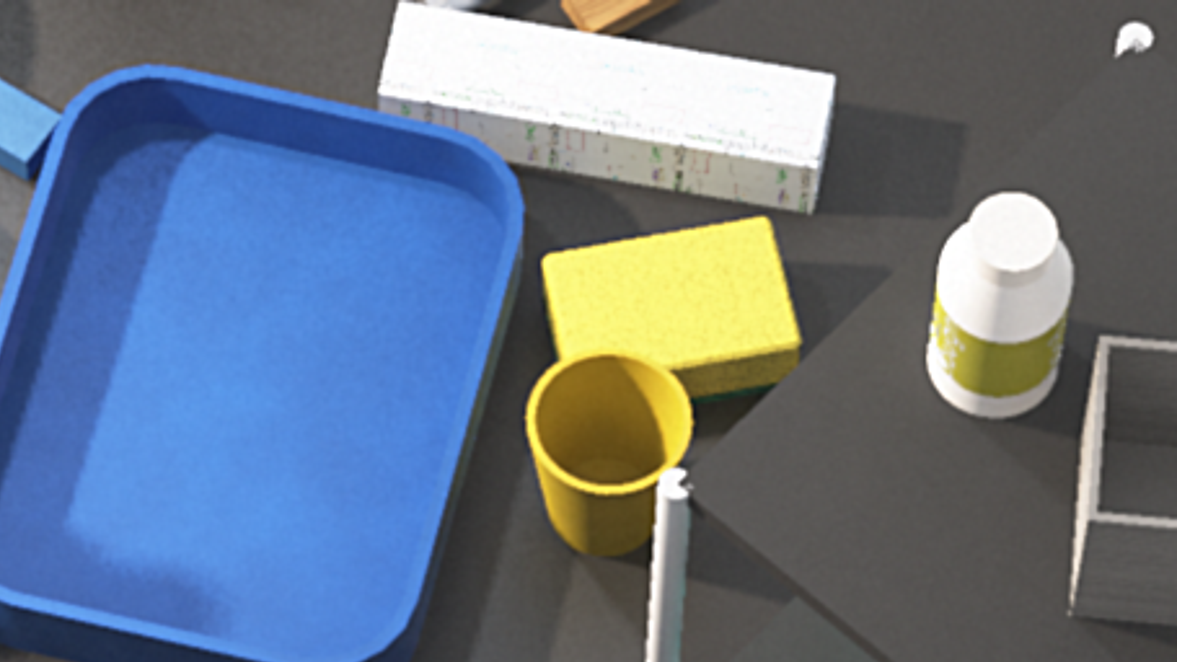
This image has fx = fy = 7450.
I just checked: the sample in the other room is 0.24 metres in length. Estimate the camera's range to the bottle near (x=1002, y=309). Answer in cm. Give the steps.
Real size: about 4.5 cm
Endpoints: (936, 294), (1064, 315)
Size in pixels = sqrt((1064 - 936)^2 + (315 - 294)^2) = 130 px
Distance = focal length * real size / size in pixels = 7450 * 4.5 / 130 = 257.9 cm
